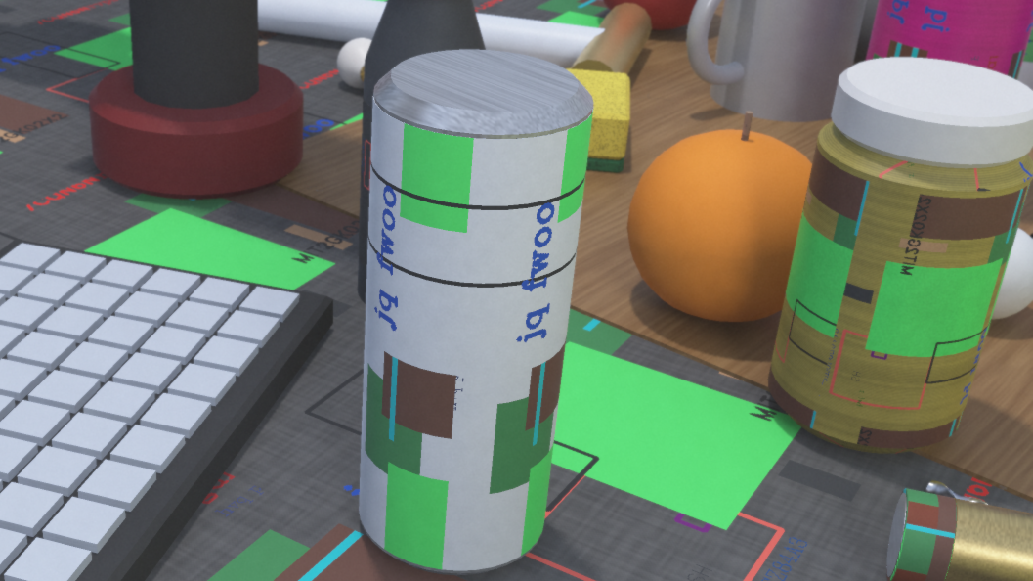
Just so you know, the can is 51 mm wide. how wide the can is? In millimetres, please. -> 51 mm wide.
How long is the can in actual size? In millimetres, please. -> 138 mm end to end.
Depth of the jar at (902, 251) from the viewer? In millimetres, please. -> The camera is 384 mm from the jar at (902, 251).
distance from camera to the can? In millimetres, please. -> The camera is 323 mm from the can.
